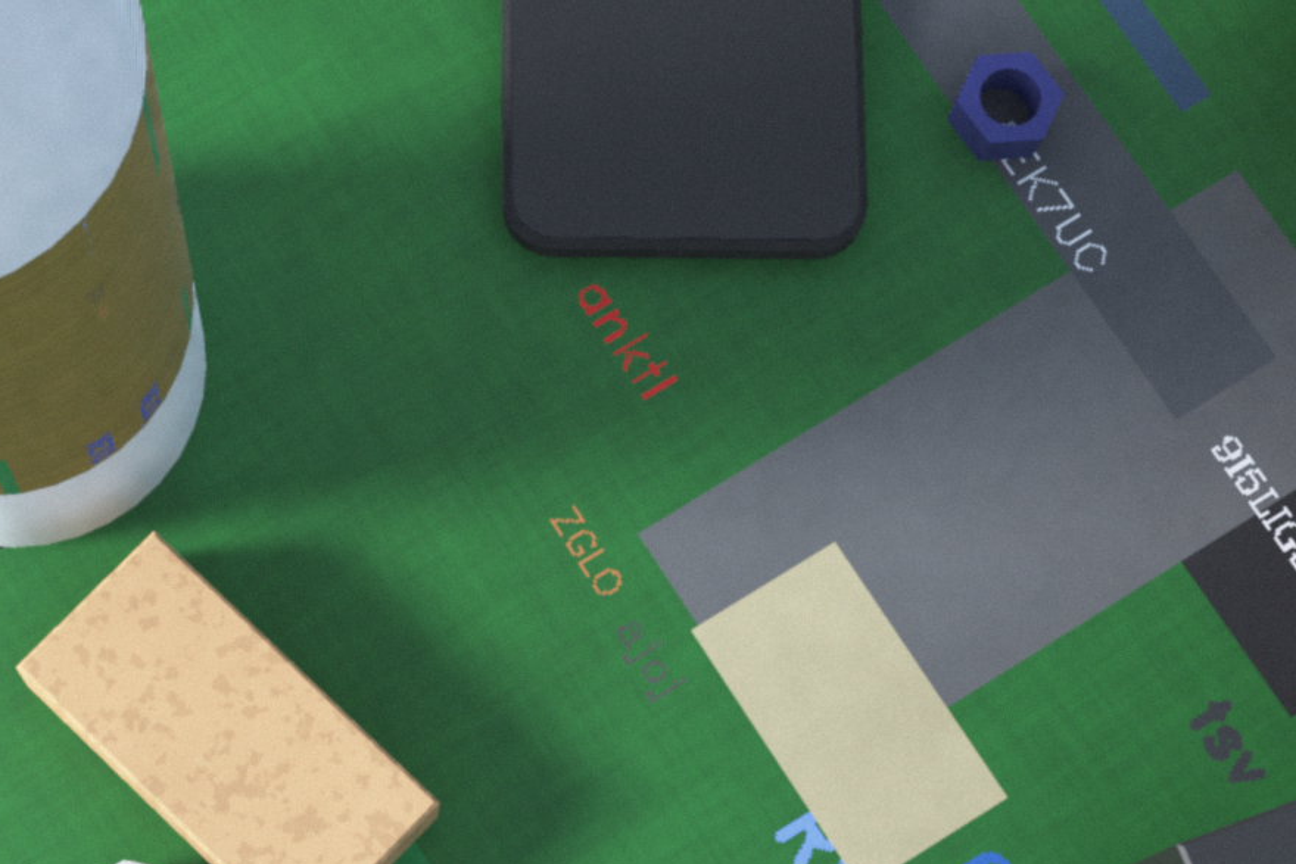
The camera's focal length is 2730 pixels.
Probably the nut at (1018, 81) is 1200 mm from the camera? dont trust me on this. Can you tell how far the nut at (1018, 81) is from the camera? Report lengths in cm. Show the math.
Actual size: about 1.9 cm
Endpoints: (964, 86), (1047, 126)
Apparent size = sqrt((1047 - 964)^2 + (126 - 86)^2) = 92 px
Distance from the camera = focal length * actual size / apparent size = 2730 * 1.9 / 92 = 56.4 cm
